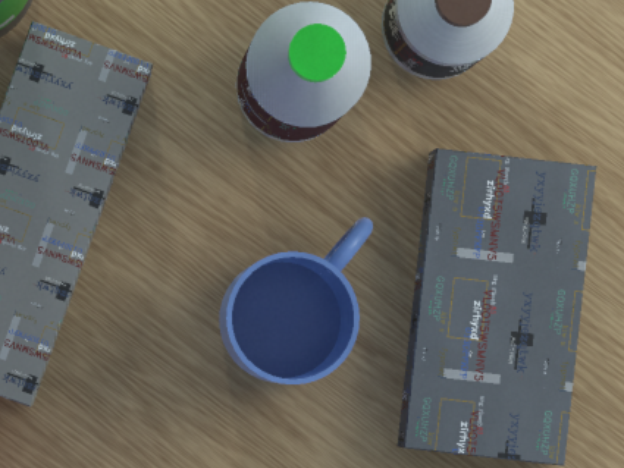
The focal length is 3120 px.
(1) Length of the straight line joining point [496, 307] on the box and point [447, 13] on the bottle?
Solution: 0.19 m
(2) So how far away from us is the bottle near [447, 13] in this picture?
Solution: 1.7 m
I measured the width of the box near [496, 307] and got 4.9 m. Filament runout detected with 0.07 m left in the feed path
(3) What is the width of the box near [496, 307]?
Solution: That 4.9 m doesn't fit this picture. I'd estimate 0.1 m.
